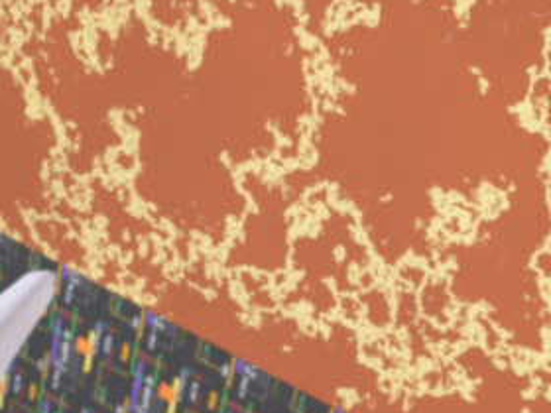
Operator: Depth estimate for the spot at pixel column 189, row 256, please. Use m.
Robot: 0.391
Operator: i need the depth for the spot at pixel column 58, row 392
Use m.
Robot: 1.704
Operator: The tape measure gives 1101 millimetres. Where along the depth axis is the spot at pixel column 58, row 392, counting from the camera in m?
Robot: 1.101
